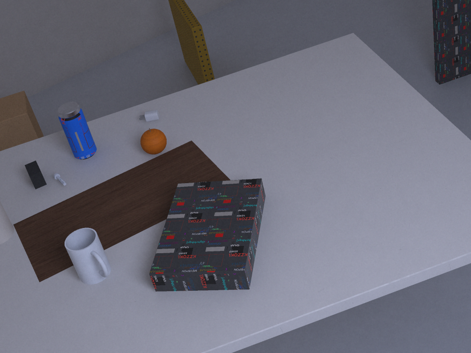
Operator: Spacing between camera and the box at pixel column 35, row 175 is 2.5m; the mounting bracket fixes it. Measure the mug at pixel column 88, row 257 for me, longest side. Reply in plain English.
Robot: The longest visible dimension of the mug at pixel column 88, row 257 is 0.16m.
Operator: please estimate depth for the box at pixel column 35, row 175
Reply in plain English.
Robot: The camera is separated from the box at pixel column 35, row 175 by 2.5m.
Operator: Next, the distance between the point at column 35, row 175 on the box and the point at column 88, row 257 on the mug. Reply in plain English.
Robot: The vector from the point at column 35, row 175 on the box to the point at column 88, row 257 on the mug has a length of 0.58m.
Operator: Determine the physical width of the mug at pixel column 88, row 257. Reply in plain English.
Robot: For the mug at pixel column 88, row 257, the width is 0.09m.
